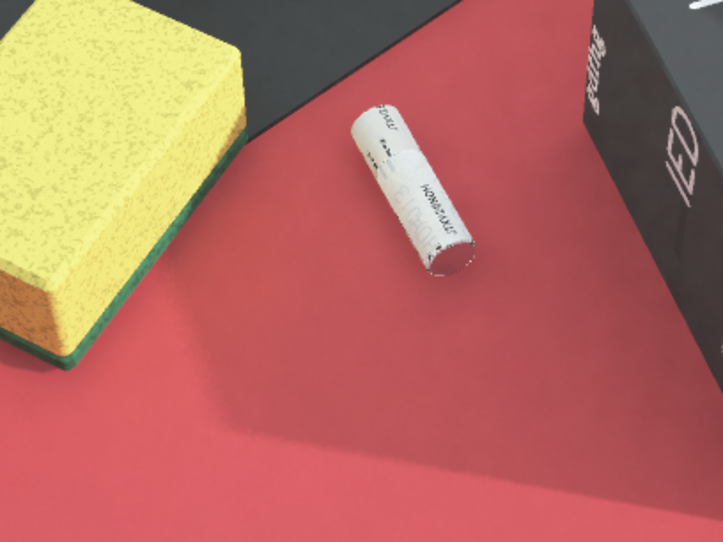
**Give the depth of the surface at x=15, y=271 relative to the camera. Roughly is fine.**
59 centimetres

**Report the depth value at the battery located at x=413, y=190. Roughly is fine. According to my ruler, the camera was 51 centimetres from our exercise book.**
63 centimetres

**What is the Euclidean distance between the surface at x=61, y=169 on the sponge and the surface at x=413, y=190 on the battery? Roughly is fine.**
9 centimetres

